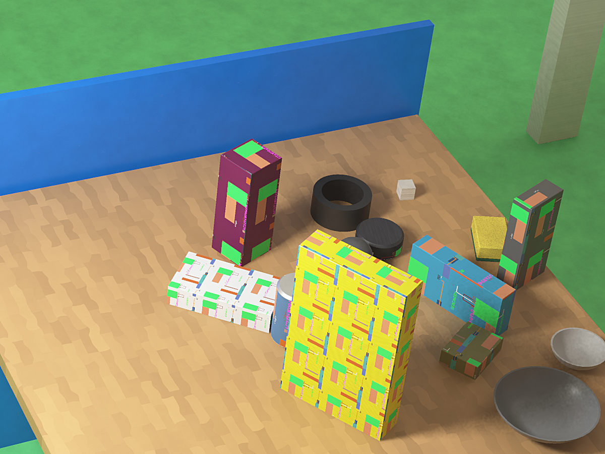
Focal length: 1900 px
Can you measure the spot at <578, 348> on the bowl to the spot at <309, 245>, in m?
0.6 m
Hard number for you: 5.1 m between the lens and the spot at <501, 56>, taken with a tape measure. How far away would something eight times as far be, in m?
40.8 m
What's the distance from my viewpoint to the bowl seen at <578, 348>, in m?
3.2 m
